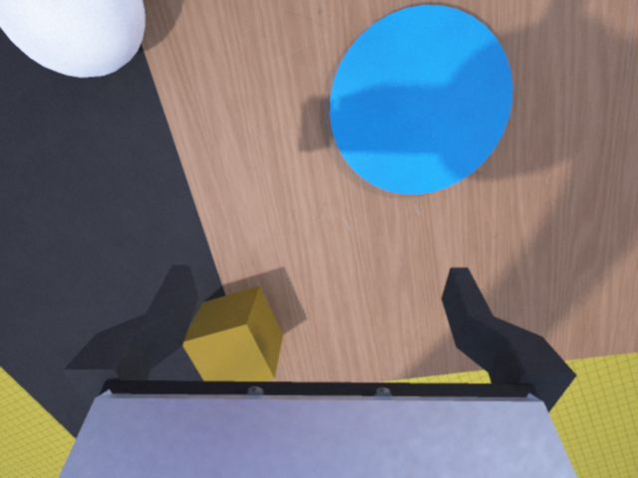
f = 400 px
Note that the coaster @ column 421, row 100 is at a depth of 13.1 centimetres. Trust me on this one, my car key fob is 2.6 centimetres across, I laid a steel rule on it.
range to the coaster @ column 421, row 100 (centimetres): 13.1
